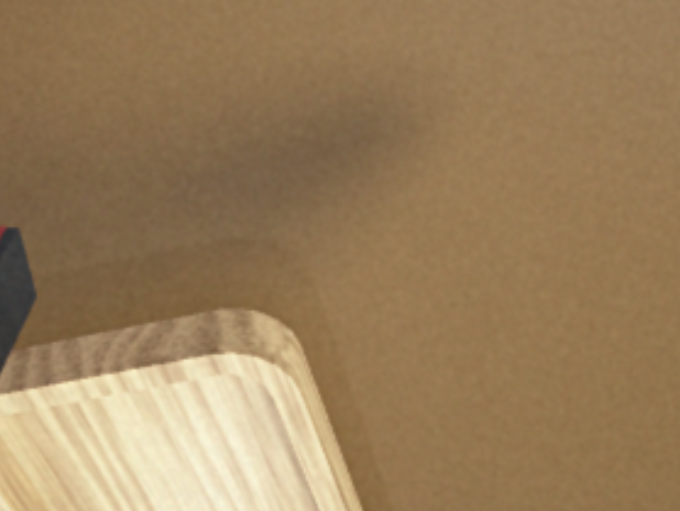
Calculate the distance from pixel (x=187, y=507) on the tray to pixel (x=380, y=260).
Roughly 0.121 m in a straight line.
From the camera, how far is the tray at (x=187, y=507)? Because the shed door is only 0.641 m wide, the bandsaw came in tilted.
Roughly 0.303 m.
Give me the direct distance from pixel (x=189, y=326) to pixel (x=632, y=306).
0.126 m or so.
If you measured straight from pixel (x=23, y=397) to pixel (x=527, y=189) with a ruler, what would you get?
About 0.149 m apart.
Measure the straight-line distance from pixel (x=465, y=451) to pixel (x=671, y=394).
0.066 m or so.
